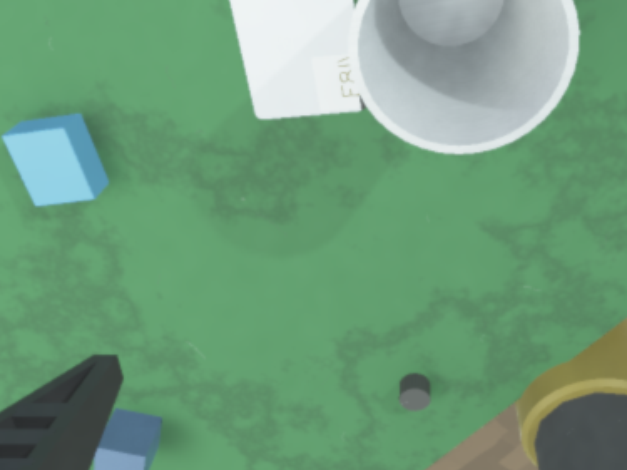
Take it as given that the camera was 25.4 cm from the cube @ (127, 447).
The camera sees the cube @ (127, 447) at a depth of 25.4 cm.
